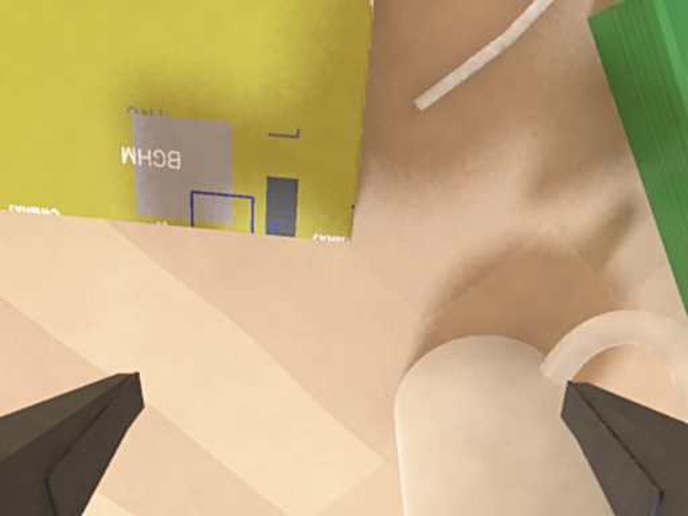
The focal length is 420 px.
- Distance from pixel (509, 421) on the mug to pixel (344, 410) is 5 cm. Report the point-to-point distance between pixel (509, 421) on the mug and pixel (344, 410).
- It's 5 cm.
